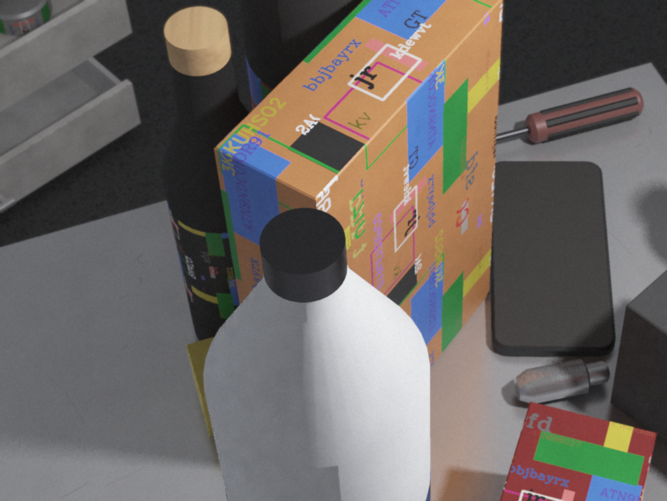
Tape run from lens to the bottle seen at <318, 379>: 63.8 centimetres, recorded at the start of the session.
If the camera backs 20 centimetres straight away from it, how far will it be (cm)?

That would be 83.8 centimetres.

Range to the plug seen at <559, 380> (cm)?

98 centimetres.

